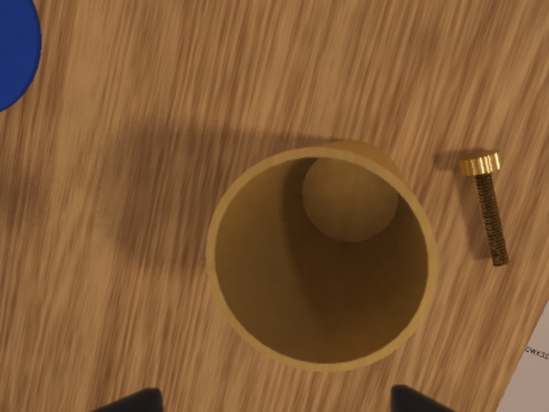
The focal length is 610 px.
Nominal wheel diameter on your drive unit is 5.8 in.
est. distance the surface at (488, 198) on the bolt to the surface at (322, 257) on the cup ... 3.1 in
